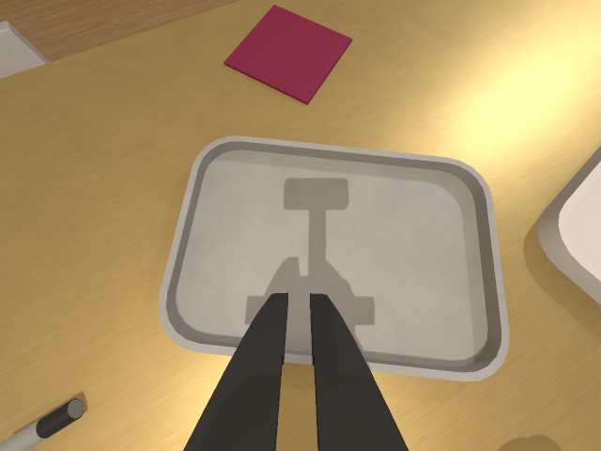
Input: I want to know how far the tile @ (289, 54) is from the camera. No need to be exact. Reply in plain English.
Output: The range from the camera to the tile @ (289, 54) is 0.28 m.
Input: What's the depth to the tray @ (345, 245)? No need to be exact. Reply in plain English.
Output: In camera coordinates, the tray @ (345, 245) has a depth of 0.22 m.
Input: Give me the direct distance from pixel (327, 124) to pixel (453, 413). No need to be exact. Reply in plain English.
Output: The distance from pixel (327, 124) to pixel (453, 413) is 0.28 m.
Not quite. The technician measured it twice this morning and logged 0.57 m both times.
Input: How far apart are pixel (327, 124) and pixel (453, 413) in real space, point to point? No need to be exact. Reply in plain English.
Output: A straight line from pixel (327, 124) to pixel (453, 413) would be 0.57 m long.
